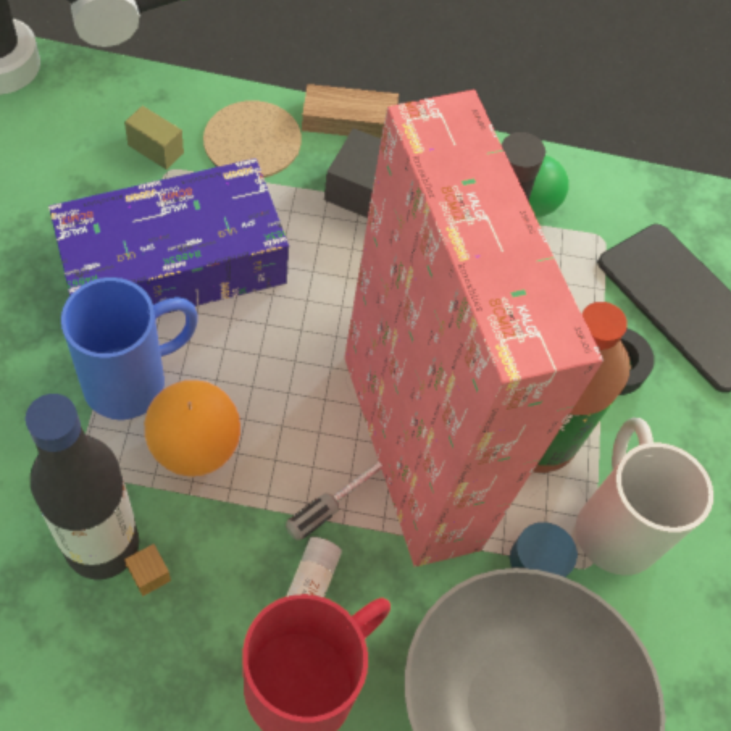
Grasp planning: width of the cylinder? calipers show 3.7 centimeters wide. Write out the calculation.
Real size ~ 3.7 cm (from the question)
No estimate is needed, so the answer is 3.7 cm.
